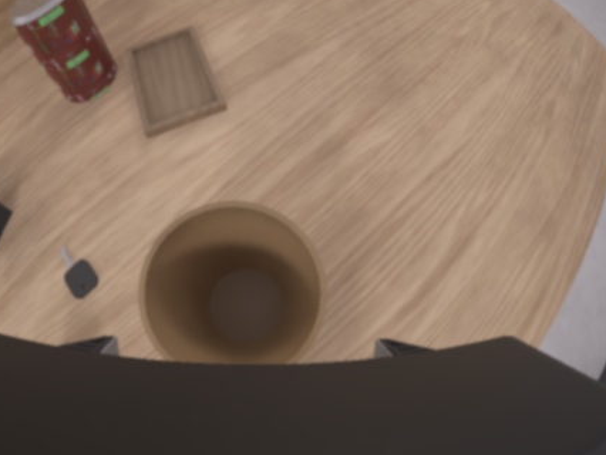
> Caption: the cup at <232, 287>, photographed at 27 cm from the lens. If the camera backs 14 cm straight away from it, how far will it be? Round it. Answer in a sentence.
That would be 41 cm.
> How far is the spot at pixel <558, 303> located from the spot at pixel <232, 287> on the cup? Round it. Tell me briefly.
Straight line: 34 cm.
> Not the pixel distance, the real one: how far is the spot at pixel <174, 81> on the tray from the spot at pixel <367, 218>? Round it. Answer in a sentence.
It comes to 25 cm.
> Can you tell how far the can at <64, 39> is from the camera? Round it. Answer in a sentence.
That's 23 cm.
